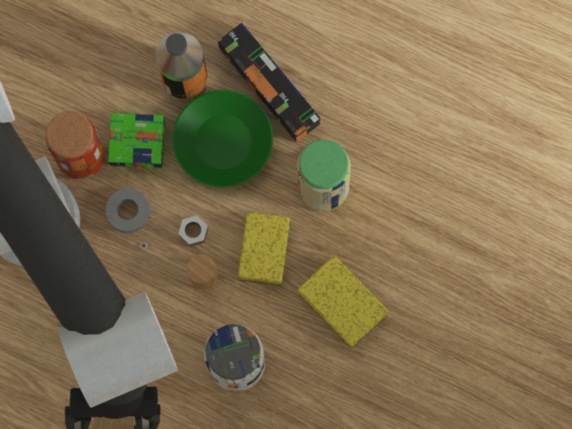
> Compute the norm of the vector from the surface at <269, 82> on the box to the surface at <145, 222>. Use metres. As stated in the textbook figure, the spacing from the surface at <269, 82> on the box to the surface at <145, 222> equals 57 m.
Roughly 0.28 m. The 57 m figure must have the wrong number or unit.
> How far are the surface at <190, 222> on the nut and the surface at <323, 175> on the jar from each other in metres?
around 0.24 m
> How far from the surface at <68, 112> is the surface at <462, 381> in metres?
around 0.69 m
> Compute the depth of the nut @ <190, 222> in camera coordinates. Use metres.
around 2.73 m
